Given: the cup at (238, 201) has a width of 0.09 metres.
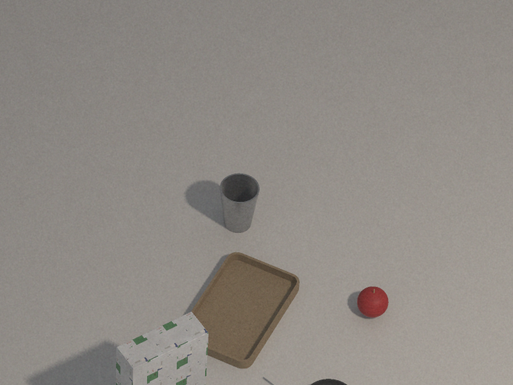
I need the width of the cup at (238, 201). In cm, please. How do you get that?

Actual size ≈ 9.0 cm (as stated)
No estimate is needed, so the answer is 9.0 cm.
